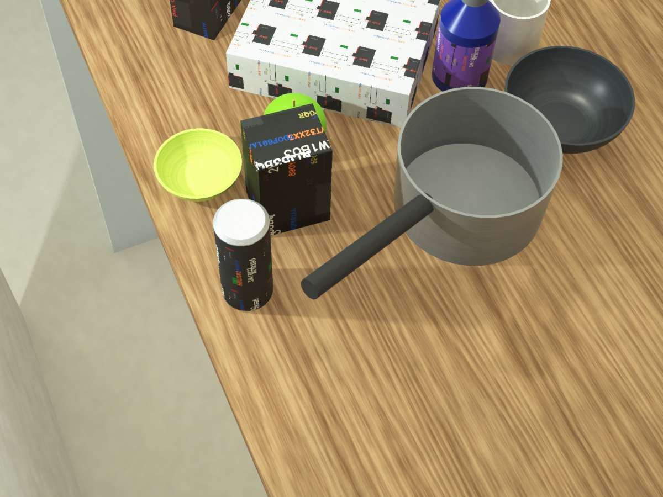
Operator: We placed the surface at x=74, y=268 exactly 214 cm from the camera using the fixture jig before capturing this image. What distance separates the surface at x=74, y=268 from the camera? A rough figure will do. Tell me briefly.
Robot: From what you told me, 214 cm.
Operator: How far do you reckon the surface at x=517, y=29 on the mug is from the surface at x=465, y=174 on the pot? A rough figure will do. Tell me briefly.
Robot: 19 cm
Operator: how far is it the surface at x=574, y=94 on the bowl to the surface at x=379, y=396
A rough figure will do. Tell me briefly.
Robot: 45 cm
